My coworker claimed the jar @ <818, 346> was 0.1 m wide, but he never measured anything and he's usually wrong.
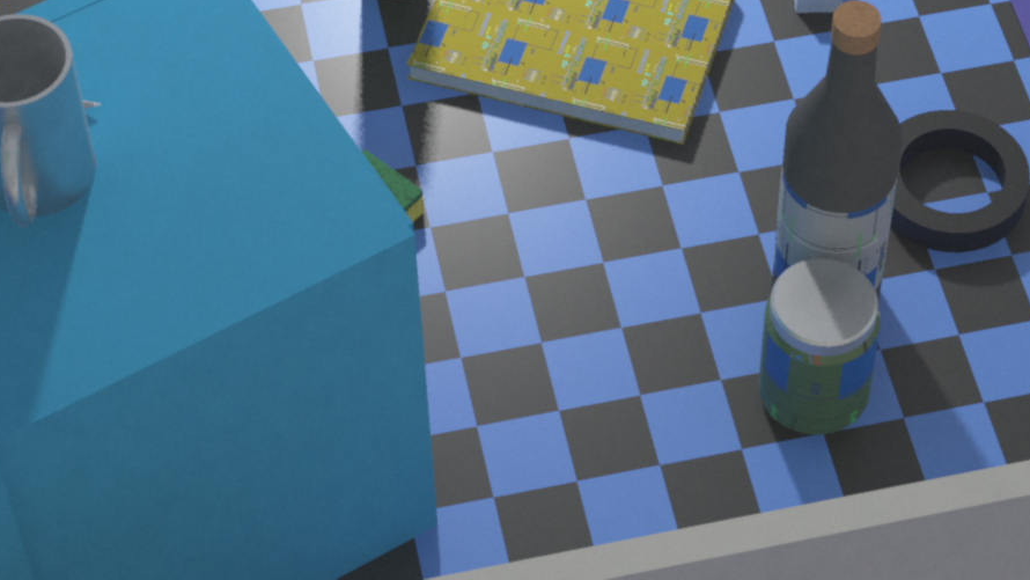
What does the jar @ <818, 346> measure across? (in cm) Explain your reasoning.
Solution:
Depth ≈ 185.5 cm
Endpoints: (763, 338), (875, 354)
Size in the image = sqrt((875 - 763)^2 + (354 - 338)^2) = 113 px
Focal length ≈ 2830 px
Physical size = depth * size in the image / focal length = 185.5 * 113 / 2830 = 7.4 cm
